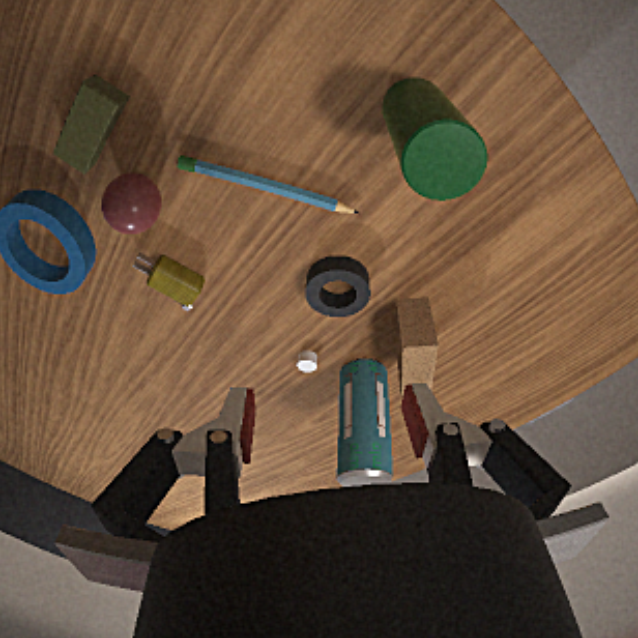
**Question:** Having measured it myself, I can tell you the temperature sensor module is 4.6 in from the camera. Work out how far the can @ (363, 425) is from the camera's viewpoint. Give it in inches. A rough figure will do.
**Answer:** The camera depth at the can @ (363, 425) is 15 in.

